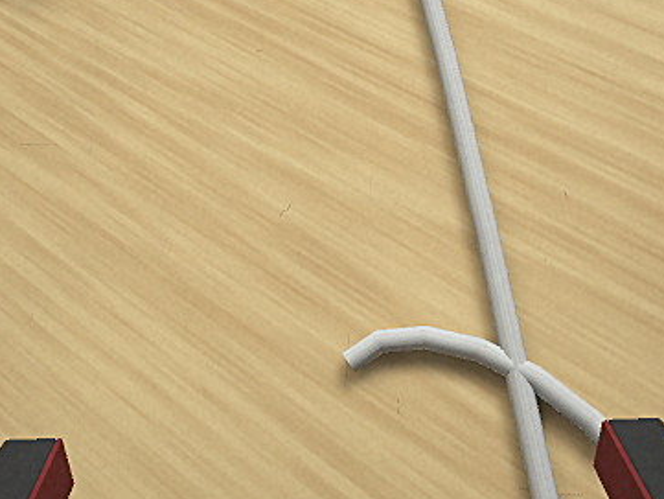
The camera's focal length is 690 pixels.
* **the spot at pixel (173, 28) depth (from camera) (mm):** 196
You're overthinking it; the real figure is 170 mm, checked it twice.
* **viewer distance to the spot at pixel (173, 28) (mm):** 170
